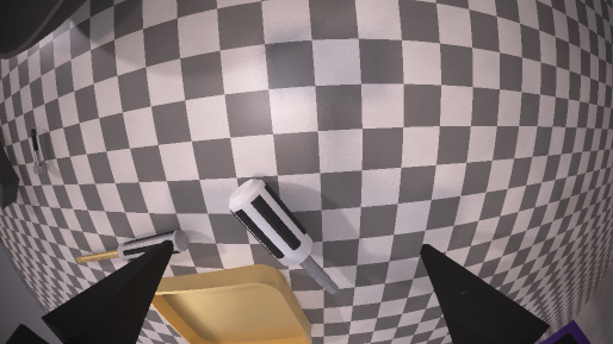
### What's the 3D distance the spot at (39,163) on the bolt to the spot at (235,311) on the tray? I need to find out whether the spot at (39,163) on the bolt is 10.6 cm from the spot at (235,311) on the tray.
18.3 cm.

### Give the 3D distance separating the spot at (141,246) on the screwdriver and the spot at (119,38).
11.9 cm.

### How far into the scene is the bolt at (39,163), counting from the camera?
10.7 cm.

